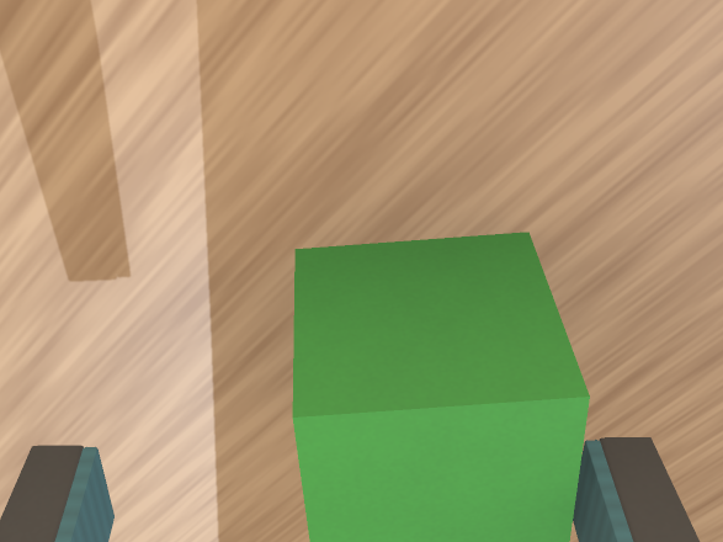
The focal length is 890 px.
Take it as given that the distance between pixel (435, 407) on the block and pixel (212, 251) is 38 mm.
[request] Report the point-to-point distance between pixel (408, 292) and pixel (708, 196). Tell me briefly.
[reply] 39 mm
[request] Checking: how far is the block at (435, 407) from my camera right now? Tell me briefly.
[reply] Depth: 87 mm.
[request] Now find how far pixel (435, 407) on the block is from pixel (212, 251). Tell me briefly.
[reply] The stated value is 38 mm.
